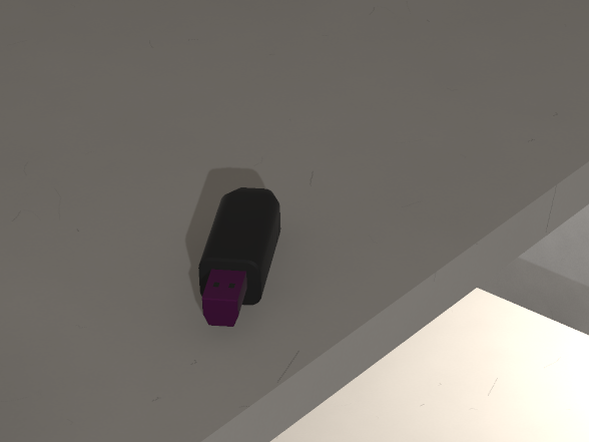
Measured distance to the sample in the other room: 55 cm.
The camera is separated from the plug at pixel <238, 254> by 49 cm.
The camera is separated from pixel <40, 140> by 56 cm.
